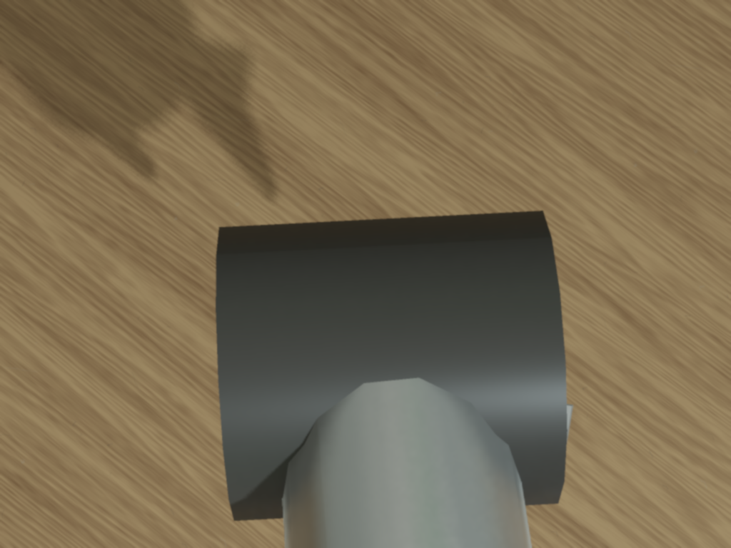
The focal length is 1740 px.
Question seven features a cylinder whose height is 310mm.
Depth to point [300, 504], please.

356mm.

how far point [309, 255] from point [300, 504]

53mm.

